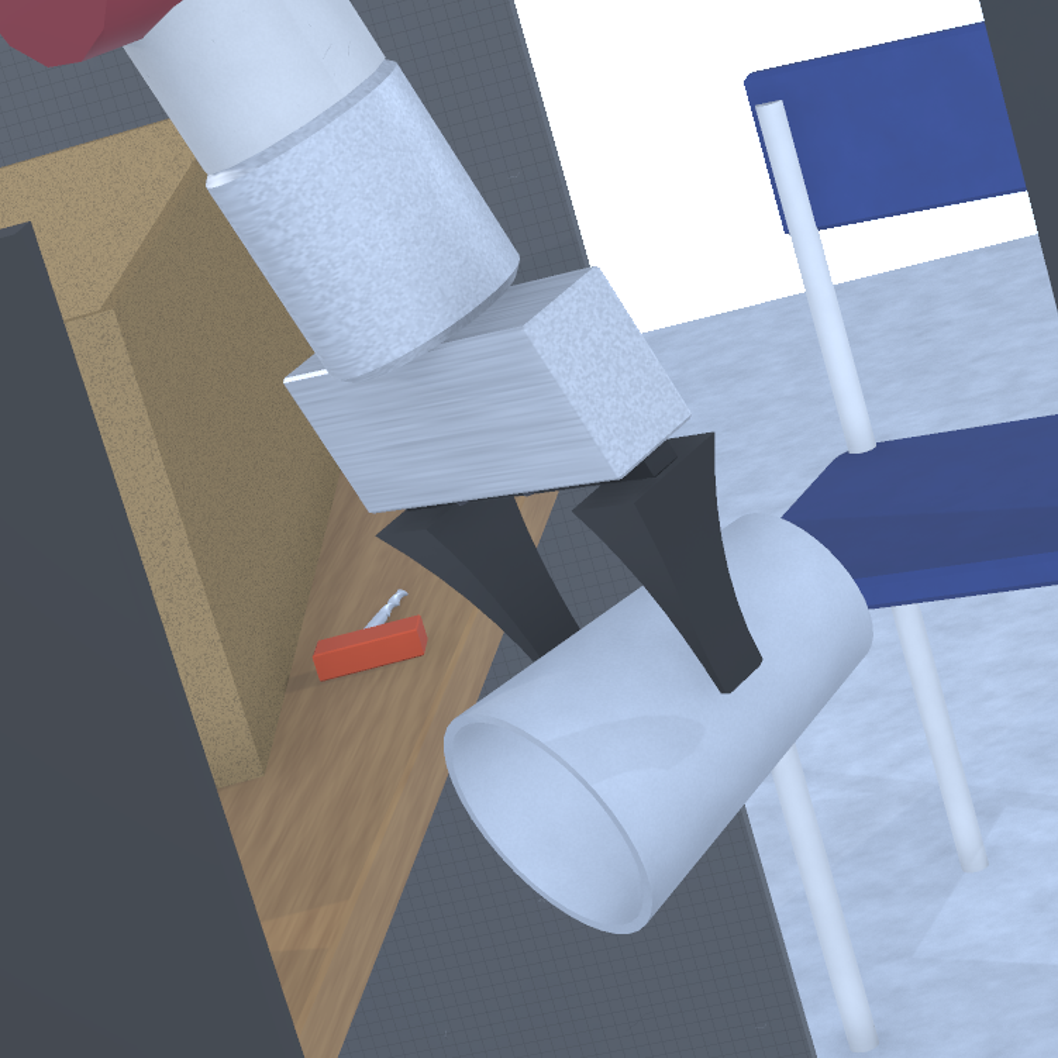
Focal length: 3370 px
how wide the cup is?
Approximately 64mm
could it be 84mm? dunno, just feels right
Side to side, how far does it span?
Approximately 64mm
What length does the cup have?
Approximately 121mm
